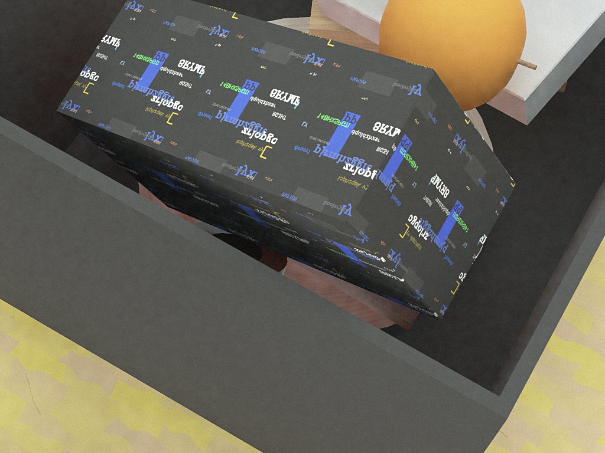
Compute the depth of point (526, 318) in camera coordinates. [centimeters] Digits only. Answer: 81.2
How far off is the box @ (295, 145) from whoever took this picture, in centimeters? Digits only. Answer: 55.8
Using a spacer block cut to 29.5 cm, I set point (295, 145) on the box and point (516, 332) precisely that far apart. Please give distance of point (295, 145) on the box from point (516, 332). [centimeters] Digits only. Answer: 29.5
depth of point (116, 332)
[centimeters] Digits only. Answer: 73.1
